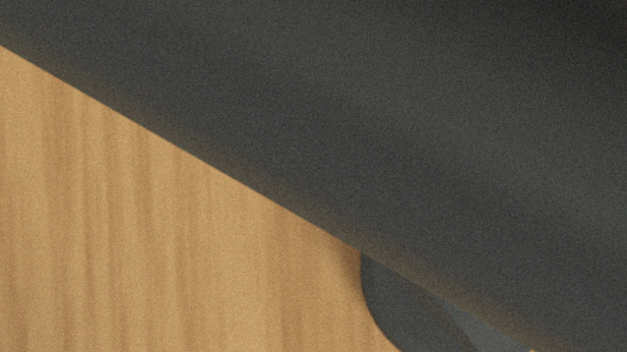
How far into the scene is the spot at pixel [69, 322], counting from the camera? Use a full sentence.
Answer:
The spot at pixel [69, 322] has a depth from the camera of 726mm.
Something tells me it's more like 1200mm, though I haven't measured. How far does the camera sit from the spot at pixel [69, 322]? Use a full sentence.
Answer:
The camera depth at the spot at pixel [69, 322] is 726mm.
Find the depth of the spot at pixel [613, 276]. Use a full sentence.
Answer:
The camera depth at the spot at pixel [613, 276] is 211mm.
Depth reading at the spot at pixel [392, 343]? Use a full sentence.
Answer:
The range from the camera to the spot at pixel [392, 343] is 716mm.
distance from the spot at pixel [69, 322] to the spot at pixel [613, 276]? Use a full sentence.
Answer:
The 3D distance between the spot at pixel [69, 322] and the spot at pixel [613, 276] comes to 531mm.
